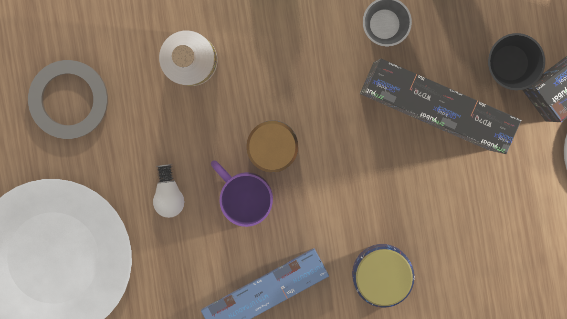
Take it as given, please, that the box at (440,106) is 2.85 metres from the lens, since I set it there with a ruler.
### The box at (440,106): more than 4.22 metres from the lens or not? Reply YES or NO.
NO

